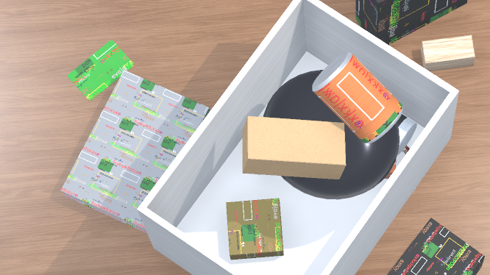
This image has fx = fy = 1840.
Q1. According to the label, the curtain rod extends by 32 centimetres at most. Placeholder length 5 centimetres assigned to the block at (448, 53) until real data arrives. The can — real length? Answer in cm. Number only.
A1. 12

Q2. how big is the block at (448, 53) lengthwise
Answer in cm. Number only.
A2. 8

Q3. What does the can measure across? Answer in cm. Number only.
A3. 7

